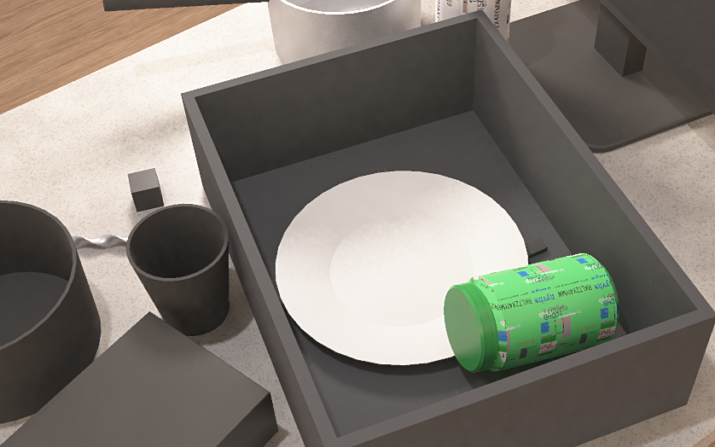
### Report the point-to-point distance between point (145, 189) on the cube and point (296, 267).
They're about 17.5 cm apart.

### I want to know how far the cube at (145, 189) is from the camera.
The depth is 99.9 cm.

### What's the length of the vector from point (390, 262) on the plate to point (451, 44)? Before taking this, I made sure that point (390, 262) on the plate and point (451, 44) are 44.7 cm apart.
44.7 cm, going by the figure you gave.

